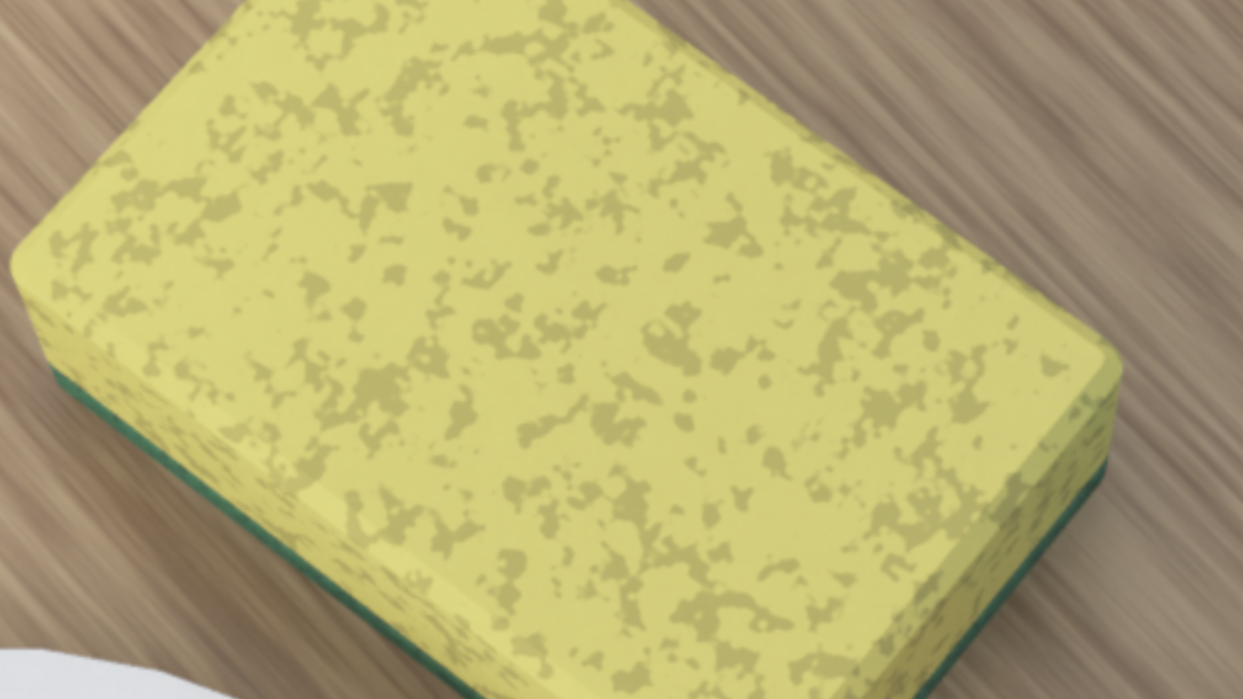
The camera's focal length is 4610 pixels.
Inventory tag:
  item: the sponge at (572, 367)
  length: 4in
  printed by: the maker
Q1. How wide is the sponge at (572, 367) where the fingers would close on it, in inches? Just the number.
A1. 2.7

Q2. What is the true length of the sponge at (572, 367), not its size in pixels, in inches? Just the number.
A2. 4

